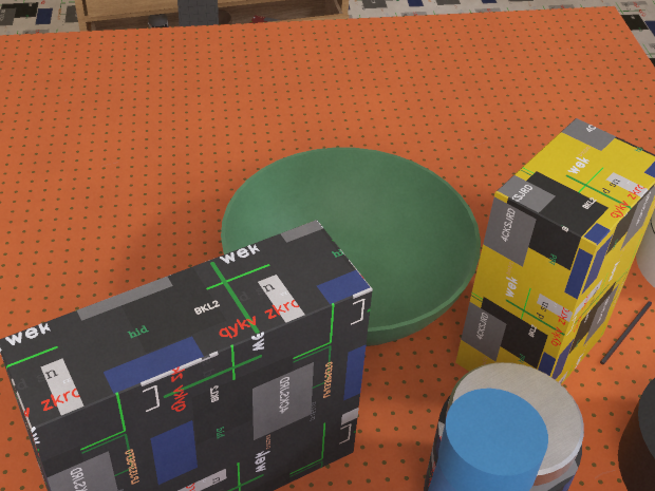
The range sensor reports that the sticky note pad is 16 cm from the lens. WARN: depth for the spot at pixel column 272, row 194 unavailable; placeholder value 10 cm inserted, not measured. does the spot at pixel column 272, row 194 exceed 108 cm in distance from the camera No.
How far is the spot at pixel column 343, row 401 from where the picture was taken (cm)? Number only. 56
